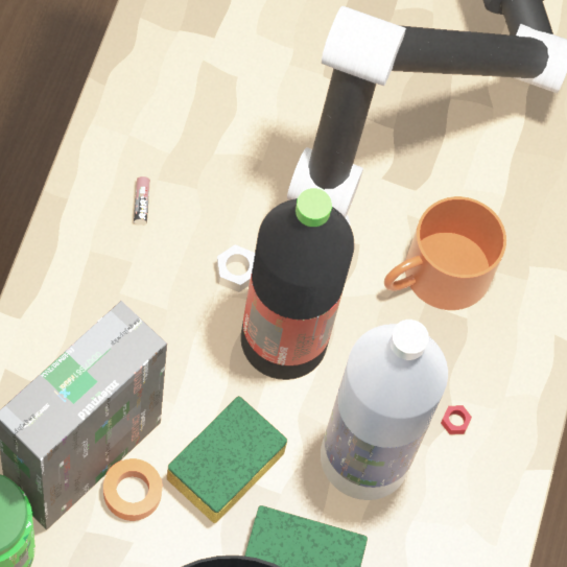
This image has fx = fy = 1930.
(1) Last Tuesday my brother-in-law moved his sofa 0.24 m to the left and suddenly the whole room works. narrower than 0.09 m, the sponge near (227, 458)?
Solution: Yes
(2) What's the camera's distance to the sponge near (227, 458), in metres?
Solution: 1.85 m
